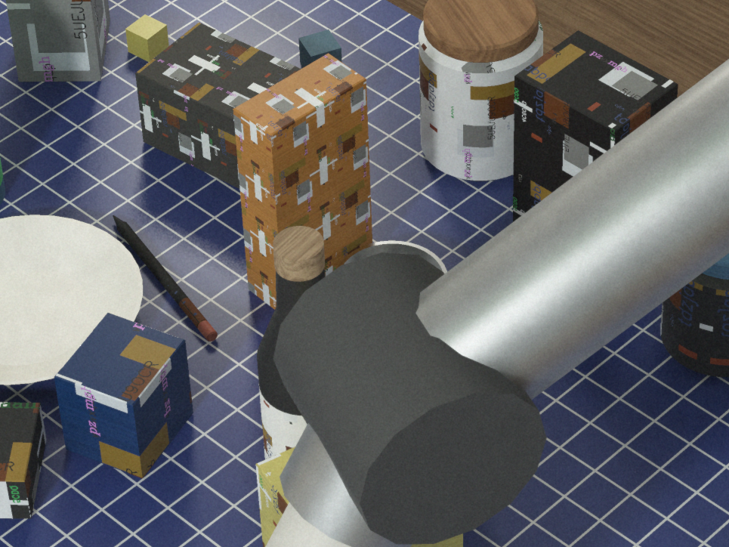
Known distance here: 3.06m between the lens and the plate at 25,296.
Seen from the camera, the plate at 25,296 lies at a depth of 3.06m.
